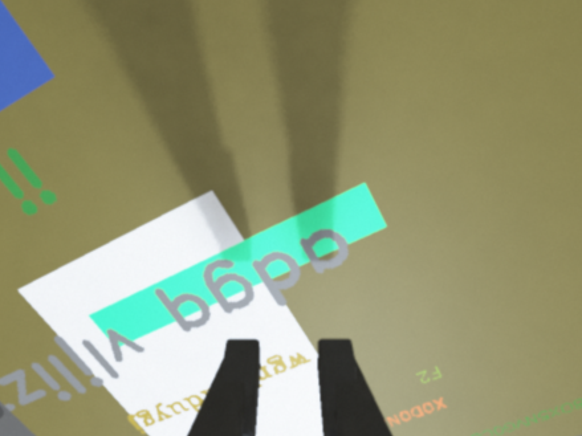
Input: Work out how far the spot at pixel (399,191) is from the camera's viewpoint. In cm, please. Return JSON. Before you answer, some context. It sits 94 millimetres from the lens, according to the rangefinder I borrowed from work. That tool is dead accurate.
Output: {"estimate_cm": 9.4}
